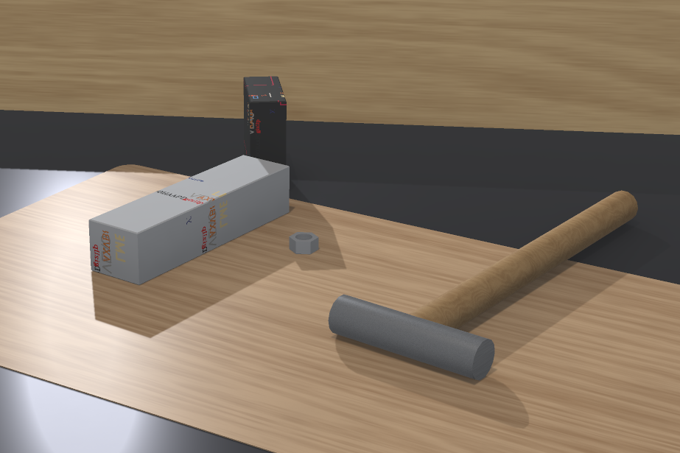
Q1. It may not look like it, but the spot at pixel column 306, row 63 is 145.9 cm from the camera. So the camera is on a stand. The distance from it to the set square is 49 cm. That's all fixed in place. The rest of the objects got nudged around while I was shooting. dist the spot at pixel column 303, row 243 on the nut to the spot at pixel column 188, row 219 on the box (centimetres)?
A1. Roughly 8.9 cm

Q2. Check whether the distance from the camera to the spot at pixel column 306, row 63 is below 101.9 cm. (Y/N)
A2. N

